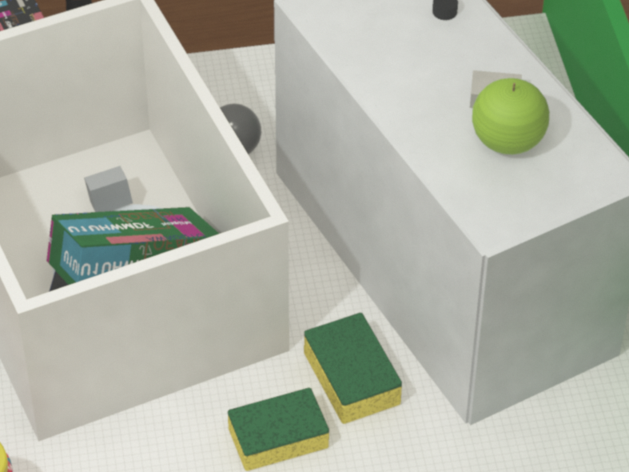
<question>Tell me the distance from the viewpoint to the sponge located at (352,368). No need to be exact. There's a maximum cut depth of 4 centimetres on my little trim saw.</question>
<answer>230 centimetres</answer>
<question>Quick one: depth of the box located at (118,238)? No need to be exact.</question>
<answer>231 centimetres</answer>
